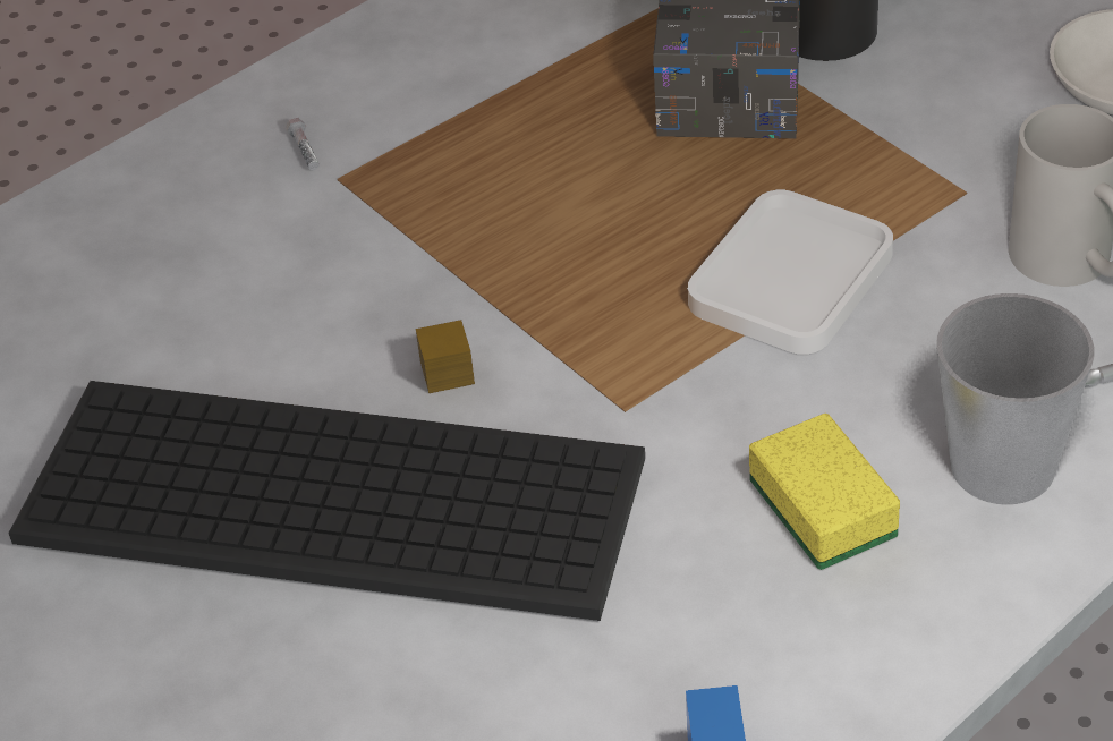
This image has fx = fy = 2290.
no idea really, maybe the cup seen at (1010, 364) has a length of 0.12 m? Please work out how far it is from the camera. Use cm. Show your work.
Actual size ≈ 12.4 cm
Edges: (967, 491), (1032, 296)
Size in the image = √((1032 − 967)² + (491 − 296)²) = 206 px
Distance = focal length × actual size ÷ size in the image = 2290 × 12.4 ÷ 206 = 137.8 cm
